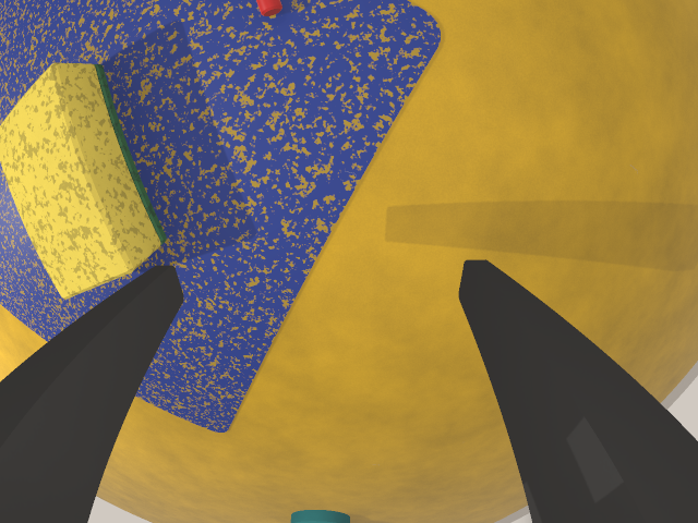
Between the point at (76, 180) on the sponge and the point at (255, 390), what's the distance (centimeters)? 18.2 cm
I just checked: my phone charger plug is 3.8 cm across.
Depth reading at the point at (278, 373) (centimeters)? 20.4 cm
